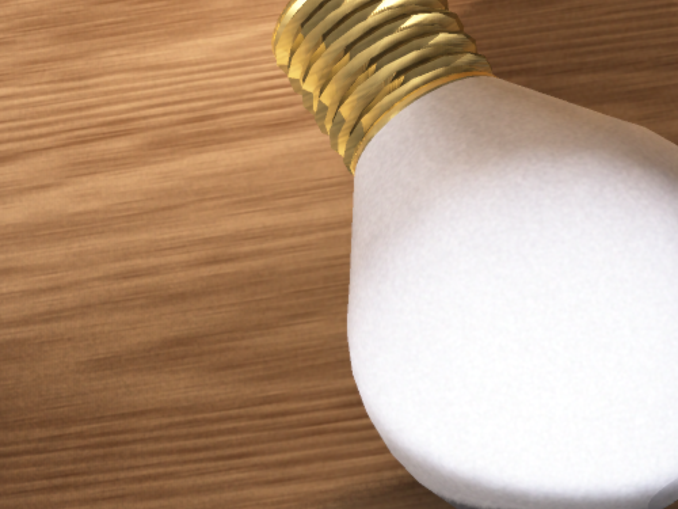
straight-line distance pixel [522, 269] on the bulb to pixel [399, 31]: 5.2 cm
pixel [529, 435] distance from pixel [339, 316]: 6.6 cm
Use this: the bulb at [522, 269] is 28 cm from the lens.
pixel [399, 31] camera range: 31.7 cm
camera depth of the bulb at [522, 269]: 28 cm
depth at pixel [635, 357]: 27.9 cm
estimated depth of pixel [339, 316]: 34.1 cm
